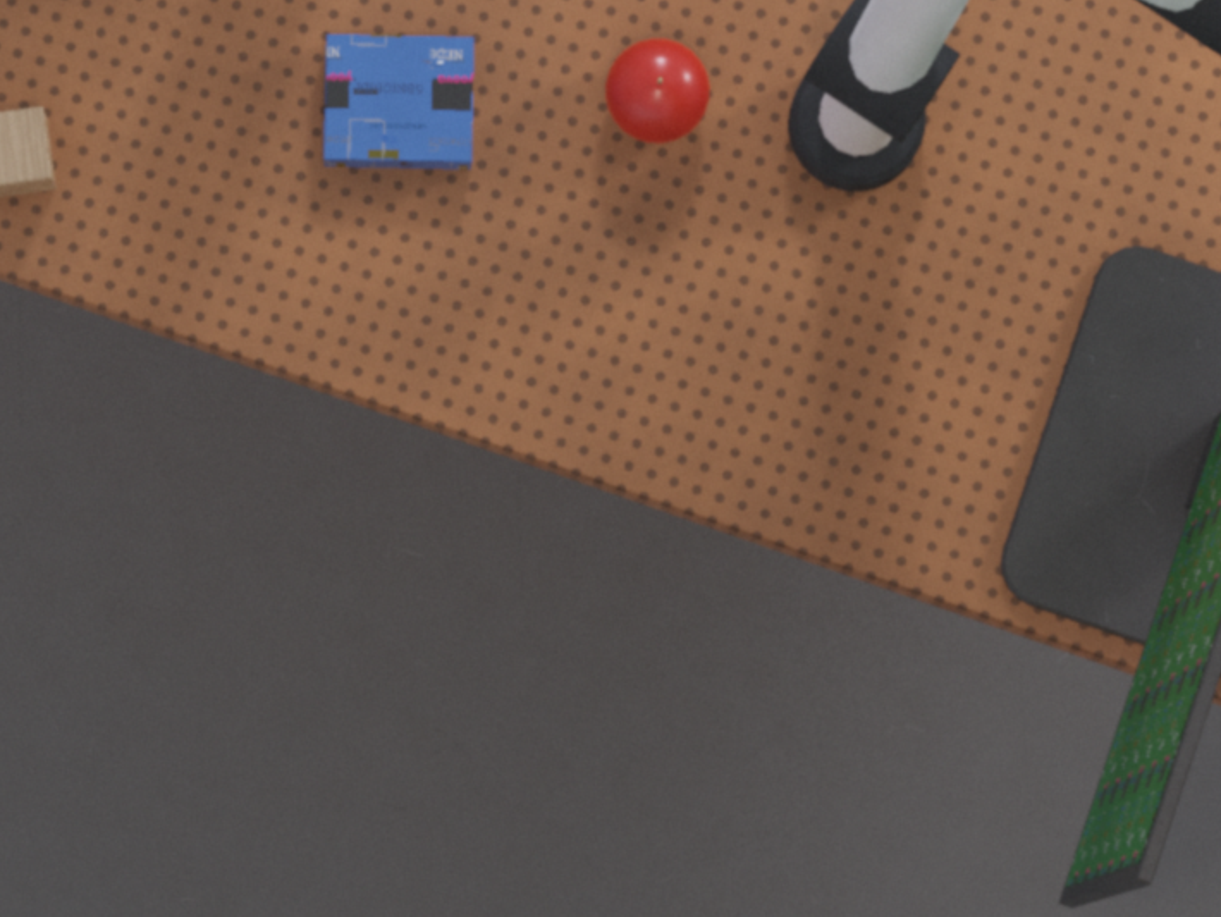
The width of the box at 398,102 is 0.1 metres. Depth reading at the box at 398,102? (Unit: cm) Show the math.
Actual size = 10.0 cm, as given
Edge pixels: (326, 100), (472, 103)
Size in the image = √((472 − 326)² + (103 − 100)²) = 146 px
Focal length ≈ 5780 px
Distance = focal length × actual size / size in the image = 5780 × 10.0 / 146 = 395.9 cm
